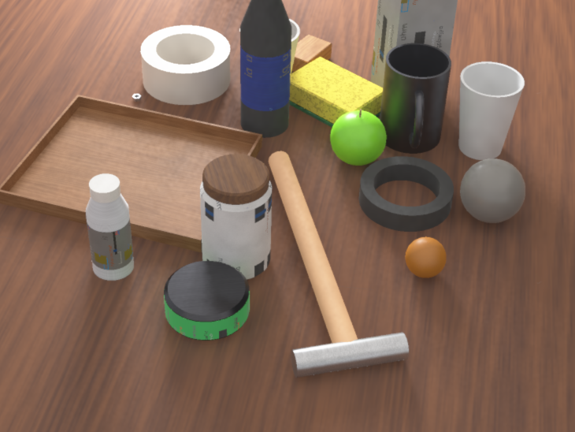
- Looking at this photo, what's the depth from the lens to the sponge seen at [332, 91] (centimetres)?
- The z-distance from the camera to the sponge seen at [332, 91] is 132 centimetres.
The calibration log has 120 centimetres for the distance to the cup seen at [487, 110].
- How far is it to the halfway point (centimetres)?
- That comes to 60 centimetres.
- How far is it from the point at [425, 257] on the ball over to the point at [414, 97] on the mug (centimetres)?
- The 3D distance between the point at [425, 257] on the ball and the point at [414, 97] on the mug comes to 22.3 centimetres.
